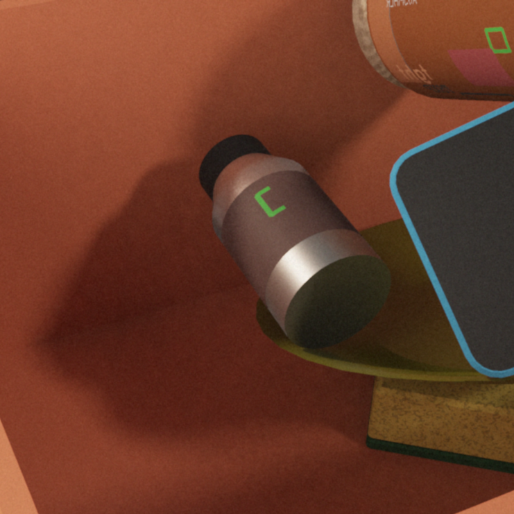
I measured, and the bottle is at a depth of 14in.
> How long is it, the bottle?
About 3.6in
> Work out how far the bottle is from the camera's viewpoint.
14in
